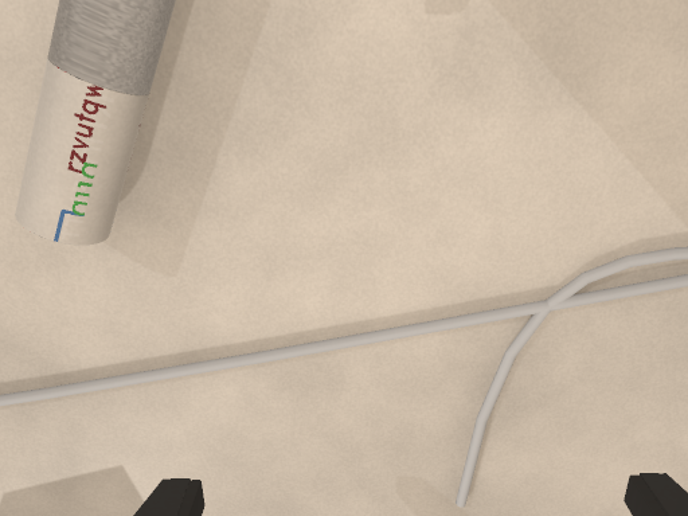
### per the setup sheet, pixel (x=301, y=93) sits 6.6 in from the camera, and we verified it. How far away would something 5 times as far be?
That would be 33 in.

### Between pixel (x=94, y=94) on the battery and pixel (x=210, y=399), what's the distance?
It comes to 4.4 in.

